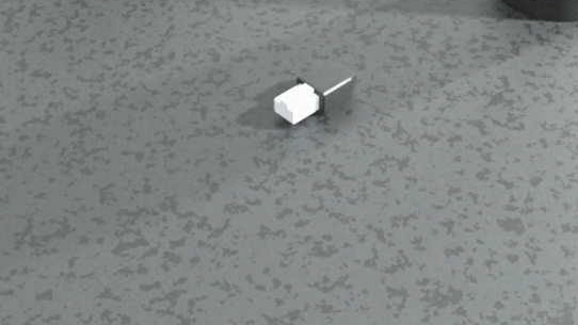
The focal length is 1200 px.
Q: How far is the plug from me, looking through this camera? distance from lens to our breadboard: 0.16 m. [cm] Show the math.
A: Physical size ~ 2.0 cm
Opposite edges: (303, 73), (327, 111)
Size in the image = sqrt((327 - 303)**2 + (111 - 73)**2) = 45 px
Depth = focal length * physical size / size in the image = 1200 * 2.0 / 45 = 53.3 cm
